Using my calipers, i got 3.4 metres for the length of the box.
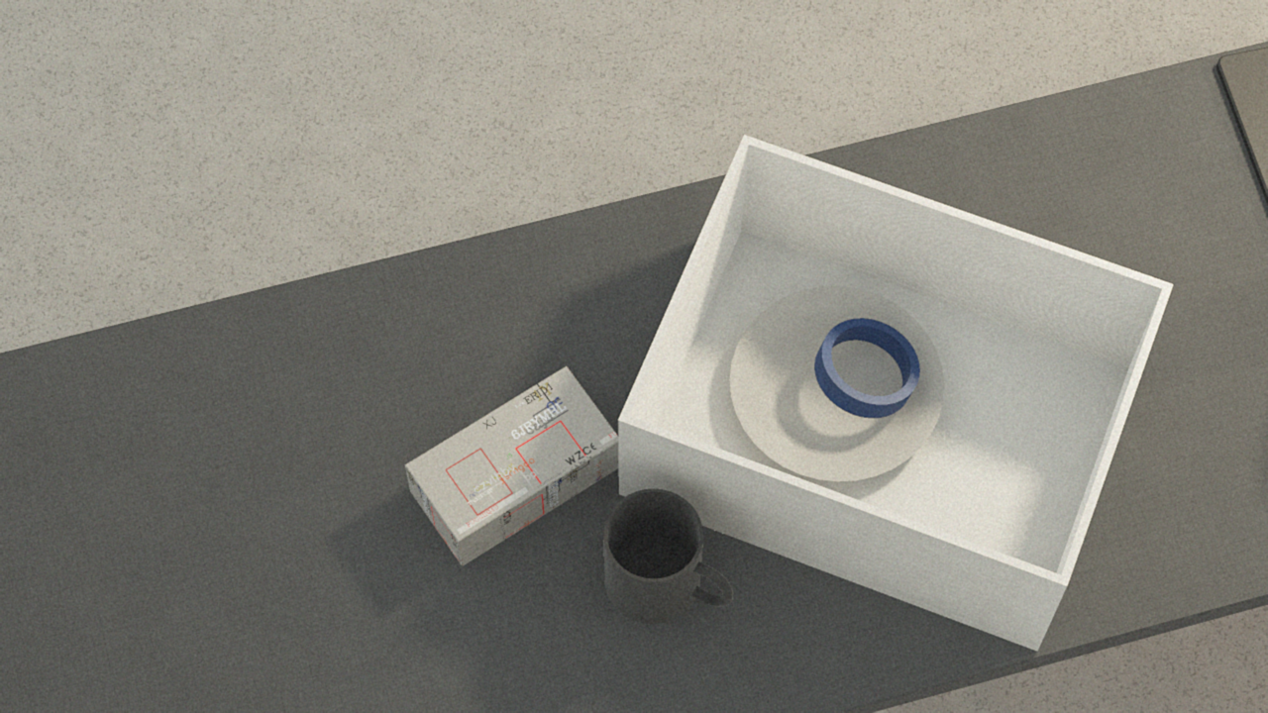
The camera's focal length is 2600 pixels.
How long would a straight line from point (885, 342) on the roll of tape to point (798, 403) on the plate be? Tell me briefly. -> ~0.1 metres
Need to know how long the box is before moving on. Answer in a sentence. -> That 3.4 metres doesn't fit this picture. I'd estimate 0.18 metres.
